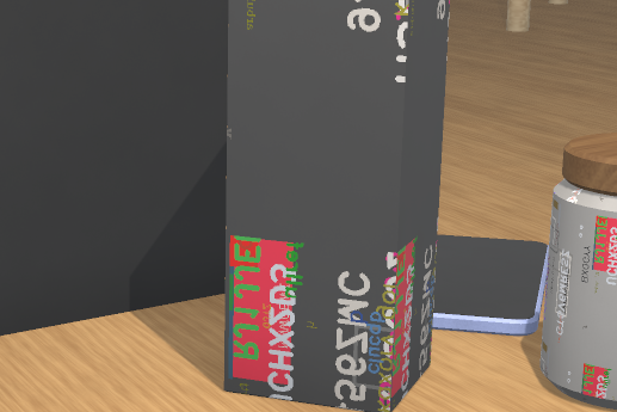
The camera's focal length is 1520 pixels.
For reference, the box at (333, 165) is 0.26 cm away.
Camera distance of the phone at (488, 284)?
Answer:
78 cm.
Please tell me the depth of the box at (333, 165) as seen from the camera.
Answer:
0.26 cm can't be right. It looks like about 60.1 cm.
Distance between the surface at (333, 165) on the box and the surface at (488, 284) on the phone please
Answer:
20.5 cm.
